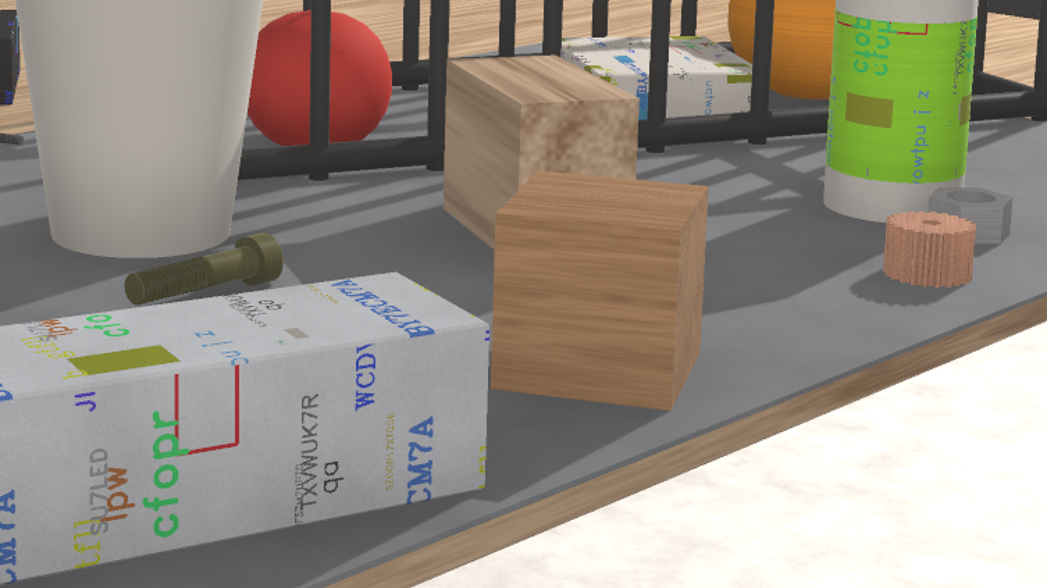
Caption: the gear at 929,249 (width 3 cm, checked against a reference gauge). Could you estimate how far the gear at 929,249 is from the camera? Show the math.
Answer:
Physical size = 3.0 cm (your figure)
Endpoints: (884, 245), (973, 252)
Apparent size = sqrt((973 - 884)^2 + (252 - 245)^2) = 89 px
Focal length ≈ 2100 px
Depth = focal length * physical size / apparent size = 2100 * 3.0 / 89 = 70.8 cm
